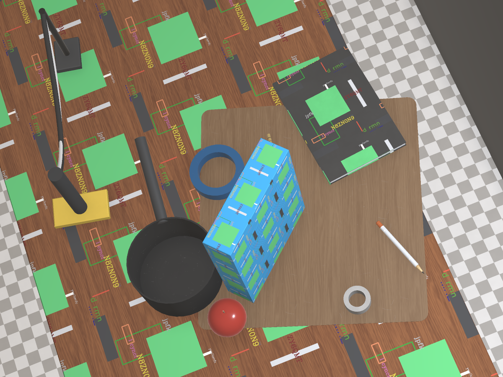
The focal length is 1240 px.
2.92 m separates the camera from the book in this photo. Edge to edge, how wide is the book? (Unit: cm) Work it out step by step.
Depth ≈ 292.0 cm (from the question)
Edge pixels: (301, 136), (375, 93)
Apparent size = √((375 - 301)² + (136 - 93)²) = 86 px
Actual size = depth · apparent size / focal length = 292.0 · 86 / 1240 = 20.3 cm
